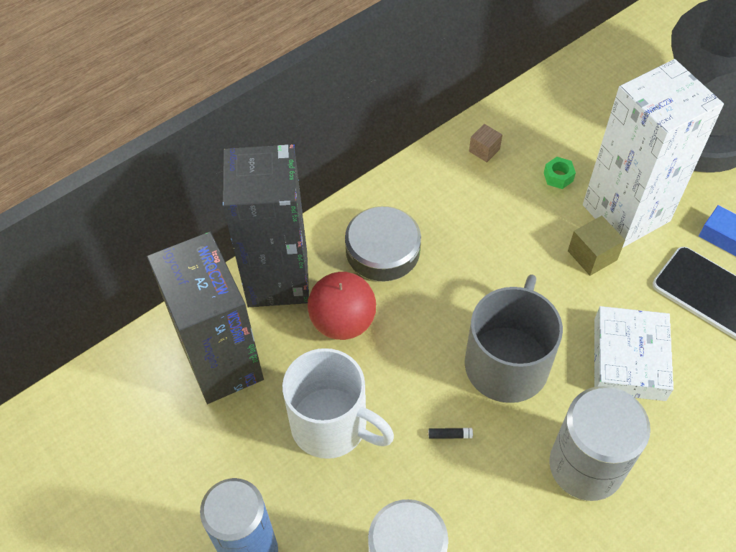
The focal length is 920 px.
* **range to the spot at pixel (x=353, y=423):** 0.877 meters.
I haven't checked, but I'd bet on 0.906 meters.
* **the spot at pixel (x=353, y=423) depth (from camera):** 0.877 meters.
